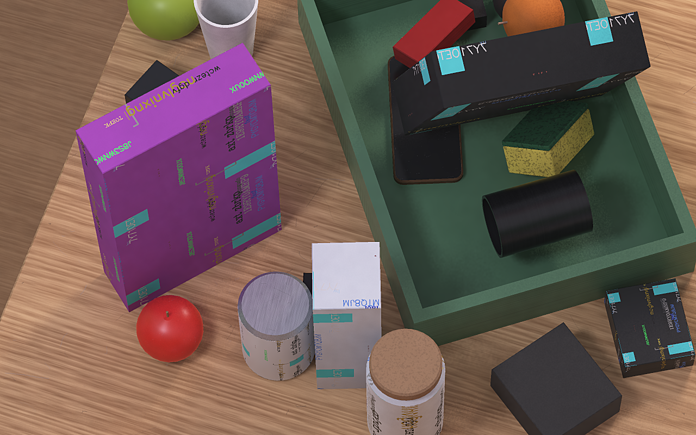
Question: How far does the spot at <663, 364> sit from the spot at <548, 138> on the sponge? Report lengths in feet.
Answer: 0.8

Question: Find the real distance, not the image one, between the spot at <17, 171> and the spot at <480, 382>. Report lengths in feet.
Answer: 4.1

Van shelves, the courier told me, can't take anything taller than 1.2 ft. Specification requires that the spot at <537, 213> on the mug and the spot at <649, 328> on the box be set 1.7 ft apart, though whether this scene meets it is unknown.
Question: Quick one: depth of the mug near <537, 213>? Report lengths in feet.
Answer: 10

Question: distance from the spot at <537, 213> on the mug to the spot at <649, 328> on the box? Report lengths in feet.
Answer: 0.5

